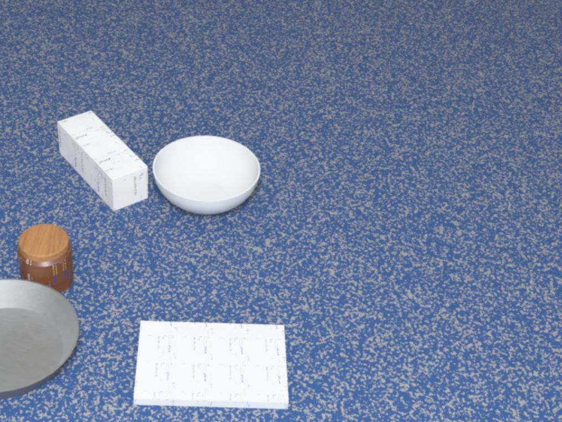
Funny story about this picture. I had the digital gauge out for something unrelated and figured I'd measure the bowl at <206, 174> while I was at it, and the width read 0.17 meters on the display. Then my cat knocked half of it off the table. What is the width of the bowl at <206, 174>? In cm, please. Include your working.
Actual span = 17.0 cm (your figure)
So the width is 17.0 cm.
